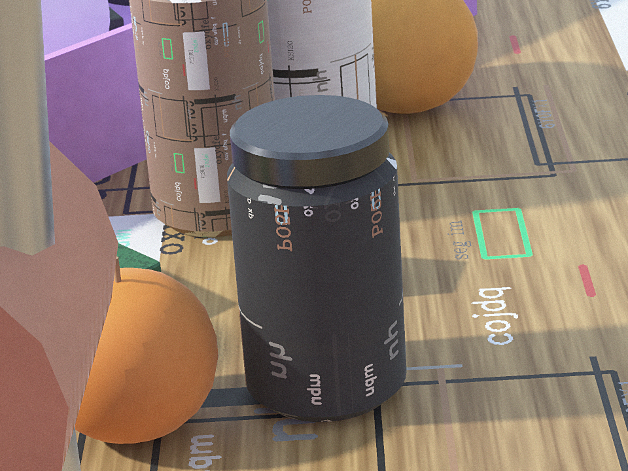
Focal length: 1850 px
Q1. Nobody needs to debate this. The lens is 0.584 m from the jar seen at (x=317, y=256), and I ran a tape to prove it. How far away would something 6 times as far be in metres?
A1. 3.504 m.

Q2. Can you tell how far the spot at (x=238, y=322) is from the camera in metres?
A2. 0.683 m.

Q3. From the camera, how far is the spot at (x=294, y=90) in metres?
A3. 0.772 m.

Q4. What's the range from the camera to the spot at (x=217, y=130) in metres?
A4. 0.723 m.

